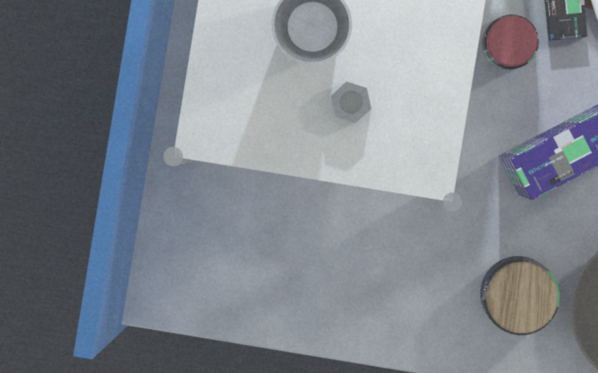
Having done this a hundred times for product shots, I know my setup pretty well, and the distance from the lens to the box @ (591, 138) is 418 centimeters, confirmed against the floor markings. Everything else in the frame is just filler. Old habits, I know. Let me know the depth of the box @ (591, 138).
418 centimeters
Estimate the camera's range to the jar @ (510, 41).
about 439 centimeters
